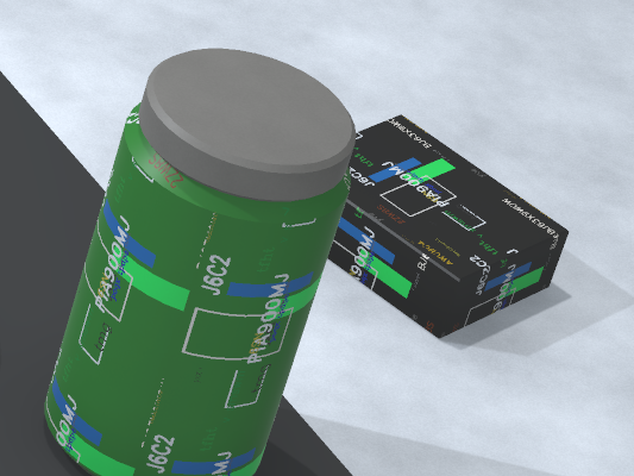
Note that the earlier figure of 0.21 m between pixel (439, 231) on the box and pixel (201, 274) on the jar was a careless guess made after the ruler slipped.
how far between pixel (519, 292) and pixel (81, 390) 0.24 m
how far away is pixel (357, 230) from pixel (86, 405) 0.19 m
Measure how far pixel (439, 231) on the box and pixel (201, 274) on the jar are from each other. 0.22 m
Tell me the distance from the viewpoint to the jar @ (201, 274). 1.38 m
